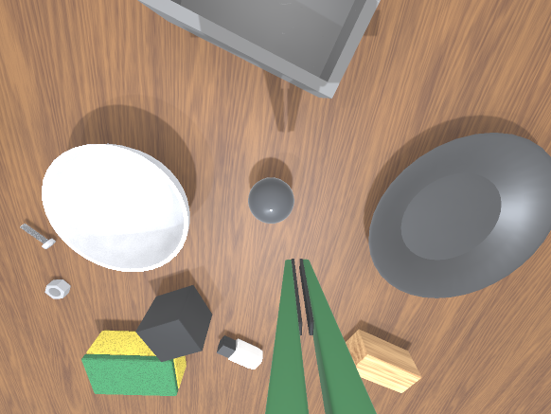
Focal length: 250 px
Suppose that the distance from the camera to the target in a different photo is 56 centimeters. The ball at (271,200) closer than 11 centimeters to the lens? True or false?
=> false
